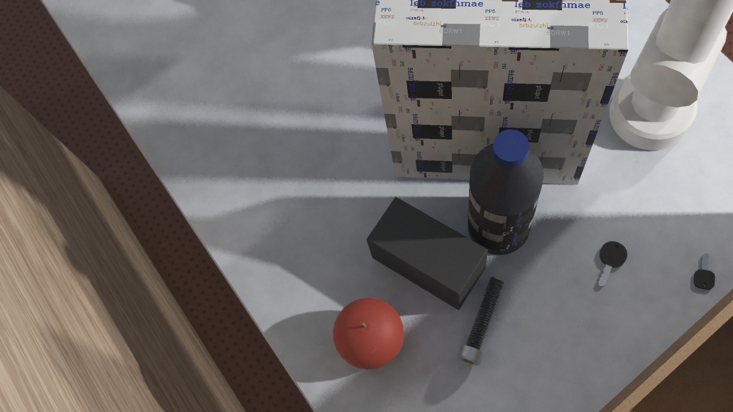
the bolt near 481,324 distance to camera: 0.804m.
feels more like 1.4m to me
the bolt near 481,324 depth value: 0.804m.
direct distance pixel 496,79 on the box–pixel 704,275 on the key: 0.329m.
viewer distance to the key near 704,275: 0.813m.
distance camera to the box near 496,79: 0.672m.
